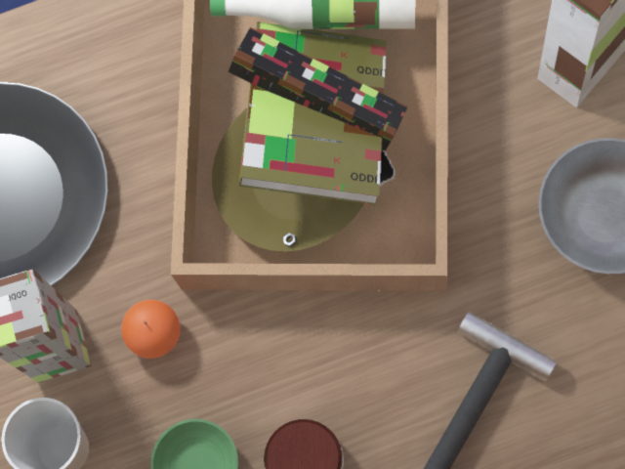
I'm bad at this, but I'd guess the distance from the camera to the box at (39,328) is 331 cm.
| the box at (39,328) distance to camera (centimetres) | 154 |
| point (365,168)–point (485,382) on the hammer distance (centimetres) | 27 |
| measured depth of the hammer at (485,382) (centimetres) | 166 |
